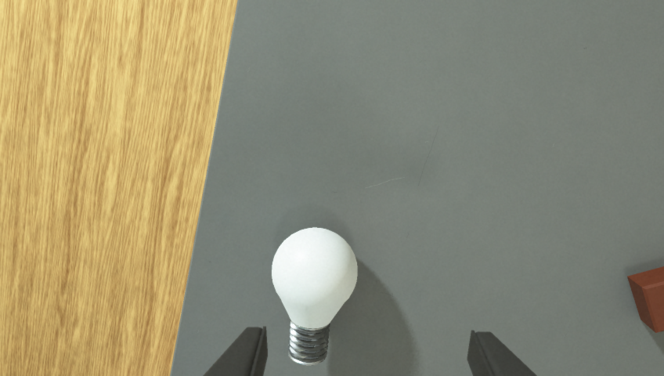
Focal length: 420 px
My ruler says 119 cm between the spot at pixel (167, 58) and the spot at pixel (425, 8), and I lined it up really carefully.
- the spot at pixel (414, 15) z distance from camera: 27 cm
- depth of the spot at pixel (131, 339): 150 cm
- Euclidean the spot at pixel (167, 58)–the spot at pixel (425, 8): 119 cm
